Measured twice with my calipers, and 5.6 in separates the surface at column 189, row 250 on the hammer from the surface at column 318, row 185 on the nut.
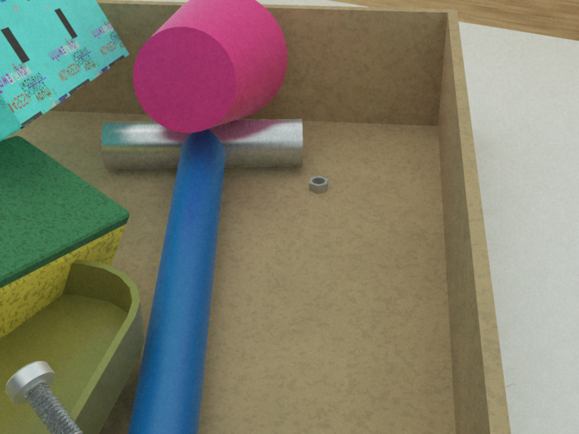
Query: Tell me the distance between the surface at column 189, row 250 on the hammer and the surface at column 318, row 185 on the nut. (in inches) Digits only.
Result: 5.6
